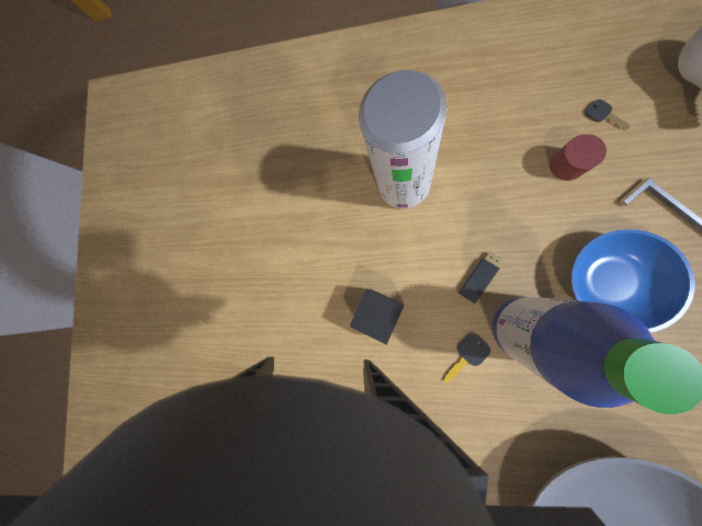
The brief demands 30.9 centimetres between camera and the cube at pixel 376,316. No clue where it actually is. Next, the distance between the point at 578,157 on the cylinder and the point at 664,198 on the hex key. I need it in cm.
Roughly 8.6 centimetres

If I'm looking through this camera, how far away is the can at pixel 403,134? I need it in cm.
Roughly 16.7 centimetres

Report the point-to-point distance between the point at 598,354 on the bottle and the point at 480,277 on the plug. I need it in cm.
Roughly 13 centimetres

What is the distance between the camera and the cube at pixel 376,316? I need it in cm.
Roughly 25.7 centimetres

